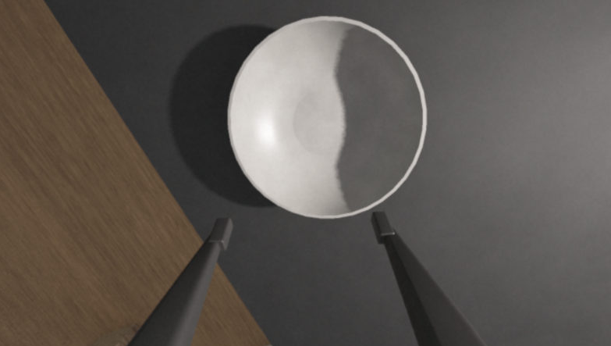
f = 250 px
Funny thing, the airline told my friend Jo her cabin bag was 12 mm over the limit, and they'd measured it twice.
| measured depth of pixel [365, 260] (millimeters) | 327 |
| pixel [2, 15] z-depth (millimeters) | 1245 |
